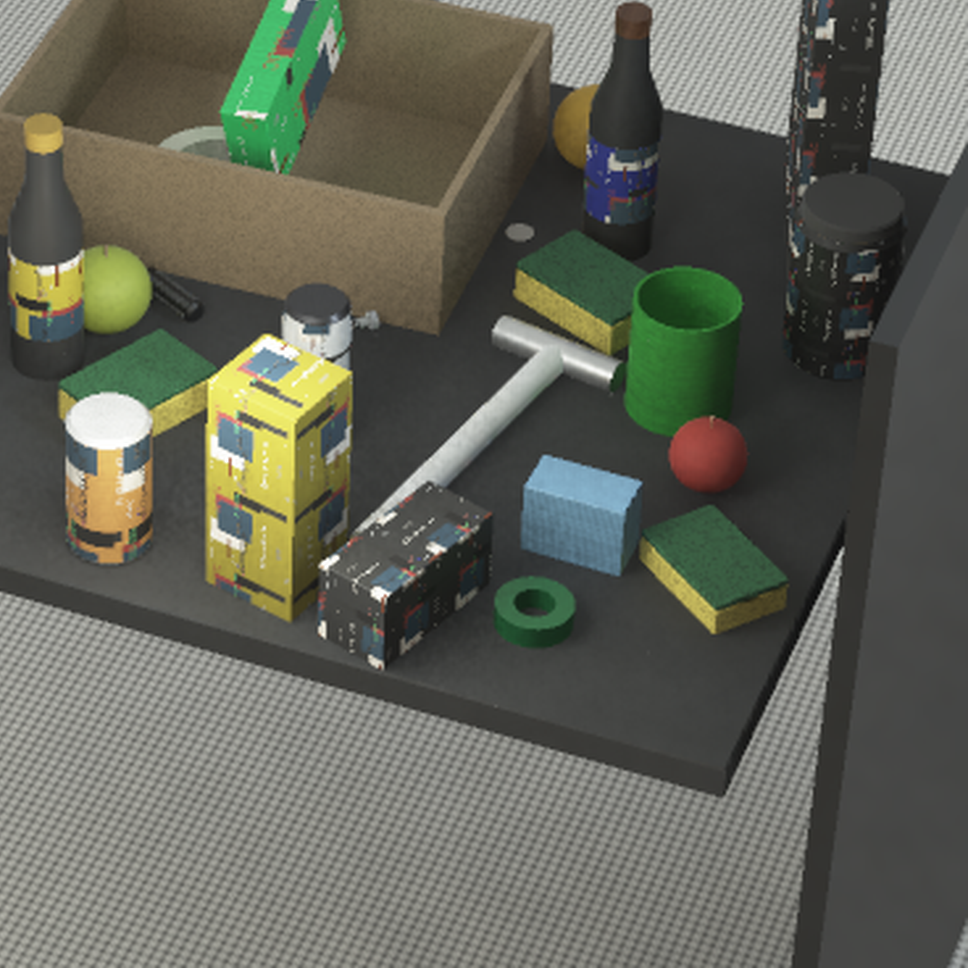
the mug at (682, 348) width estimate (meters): 0.08
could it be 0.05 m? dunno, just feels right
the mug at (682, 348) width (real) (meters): 0.08
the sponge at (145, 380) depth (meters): 3.42
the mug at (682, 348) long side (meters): 0.13
